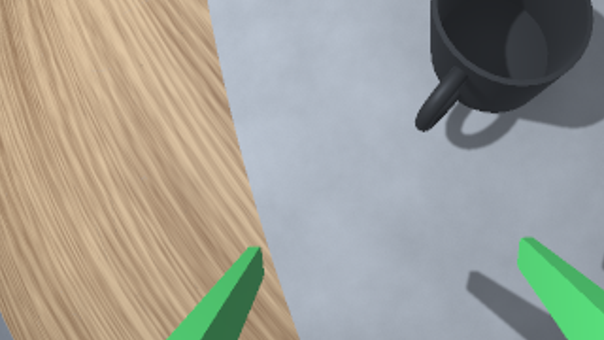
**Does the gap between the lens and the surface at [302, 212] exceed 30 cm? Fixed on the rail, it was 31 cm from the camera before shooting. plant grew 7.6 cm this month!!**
Yes.

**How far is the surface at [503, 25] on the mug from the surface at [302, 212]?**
21.1 cm.

